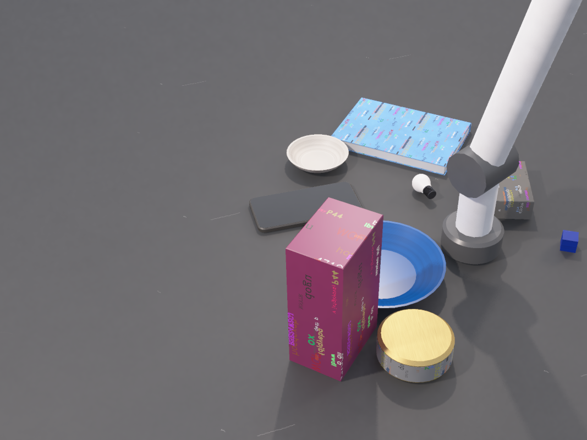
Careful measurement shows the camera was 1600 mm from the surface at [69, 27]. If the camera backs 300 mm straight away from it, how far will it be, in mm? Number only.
1900
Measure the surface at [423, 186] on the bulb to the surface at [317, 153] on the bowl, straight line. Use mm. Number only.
177
